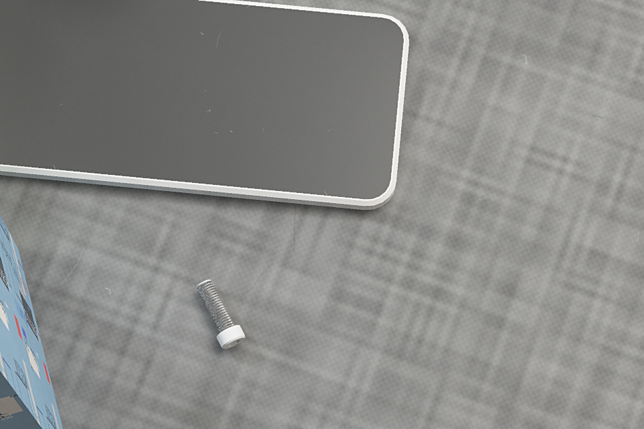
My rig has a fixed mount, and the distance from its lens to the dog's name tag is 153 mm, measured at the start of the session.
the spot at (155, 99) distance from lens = 706 mm
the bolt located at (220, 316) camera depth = 683 mm
